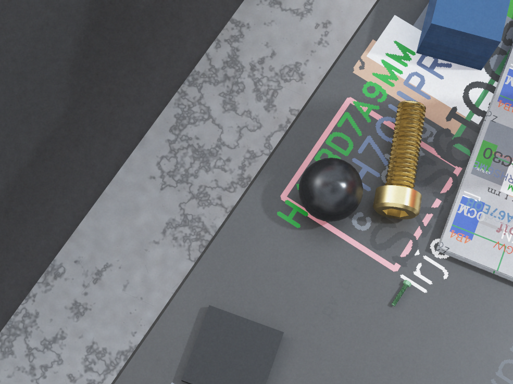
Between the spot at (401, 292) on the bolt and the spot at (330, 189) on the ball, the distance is 8.7 cm.
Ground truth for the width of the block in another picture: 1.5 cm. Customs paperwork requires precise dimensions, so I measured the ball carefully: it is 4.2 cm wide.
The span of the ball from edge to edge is 4.2 cm.
